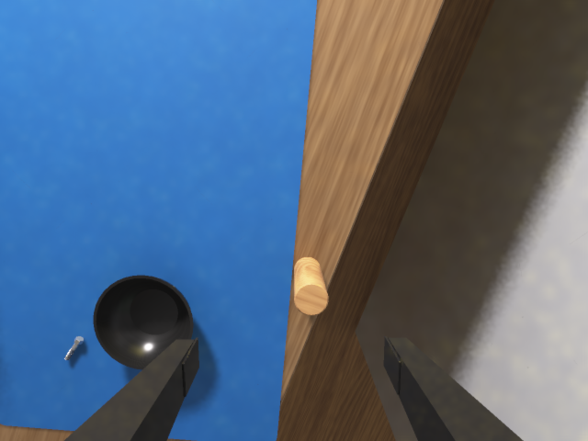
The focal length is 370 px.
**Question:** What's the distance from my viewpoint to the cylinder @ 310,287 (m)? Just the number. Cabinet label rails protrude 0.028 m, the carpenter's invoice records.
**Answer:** 0.298

